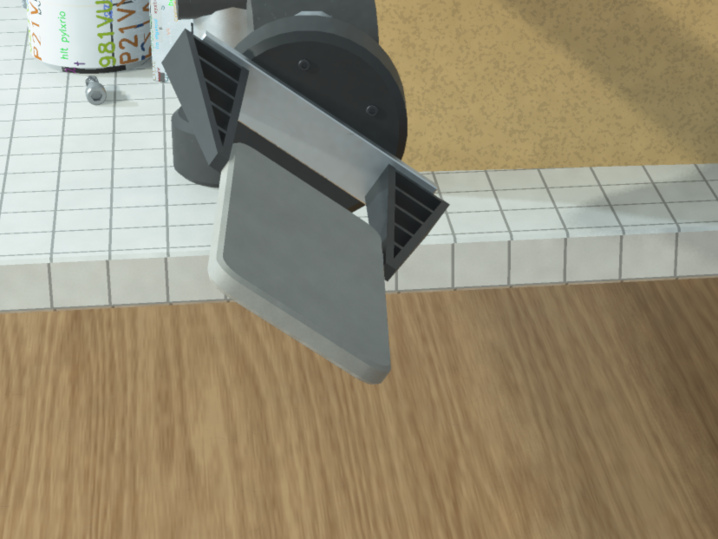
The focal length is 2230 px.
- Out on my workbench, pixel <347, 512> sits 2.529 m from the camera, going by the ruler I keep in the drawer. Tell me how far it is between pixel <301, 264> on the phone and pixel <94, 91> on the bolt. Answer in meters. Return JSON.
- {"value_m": 0.731}
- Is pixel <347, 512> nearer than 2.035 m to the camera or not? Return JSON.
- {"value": false}
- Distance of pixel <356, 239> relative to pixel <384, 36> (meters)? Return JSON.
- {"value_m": 0.479}
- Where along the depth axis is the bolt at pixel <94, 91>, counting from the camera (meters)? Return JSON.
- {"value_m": 1.581}
